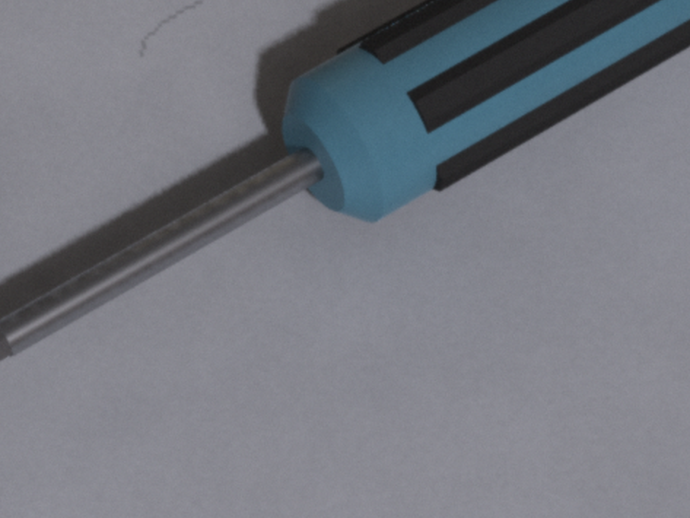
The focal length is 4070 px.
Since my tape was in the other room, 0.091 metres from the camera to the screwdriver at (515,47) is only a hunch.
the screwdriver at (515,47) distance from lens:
0.438 metres.
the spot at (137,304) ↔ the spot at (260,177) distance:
0.02 metres.
